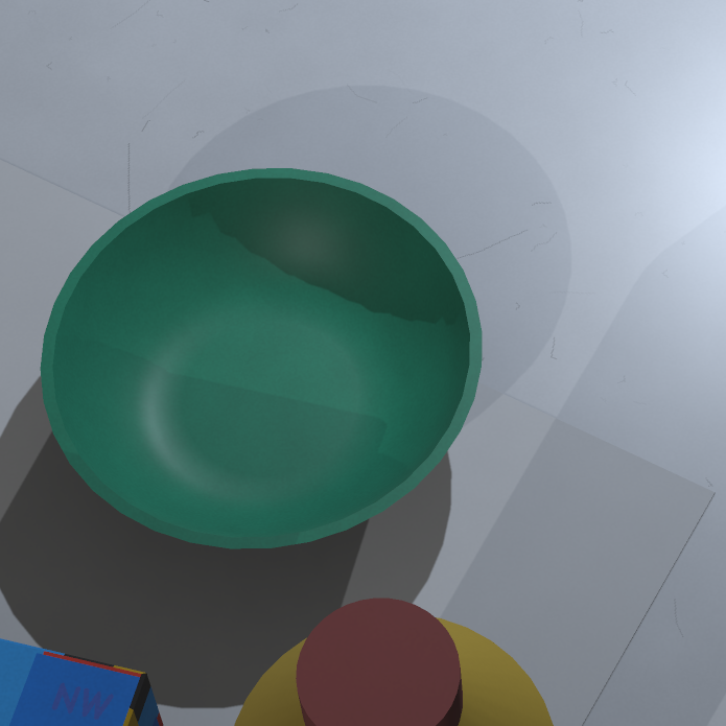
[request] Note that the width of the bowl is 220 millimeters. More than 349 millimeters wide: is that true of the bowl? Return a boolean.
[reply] false
